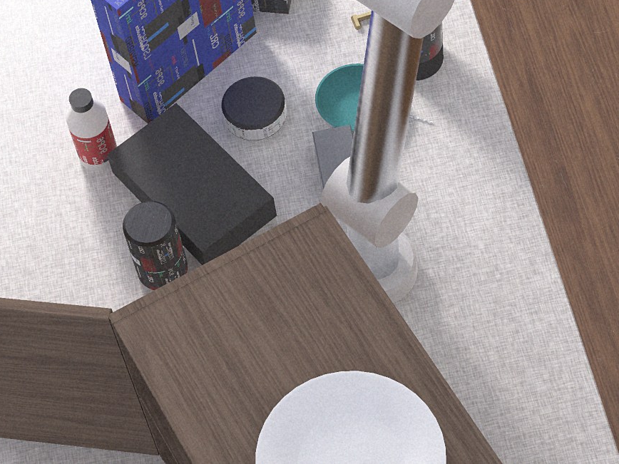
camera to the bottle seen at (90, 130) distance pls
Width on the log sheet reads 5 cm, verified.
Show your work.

Real size ≈ 5.0 cm (given)
Edges: (71, 135), (109, 122)
Size in pixels = √((109 − 71)² + (135 − 122)²) = 40 px
Focal length ≈ 1870 px
Distance from the camera = focal length × real size ÷ size in pixels = 1870 × 5.0 ÷ 40 = 233.8 cm
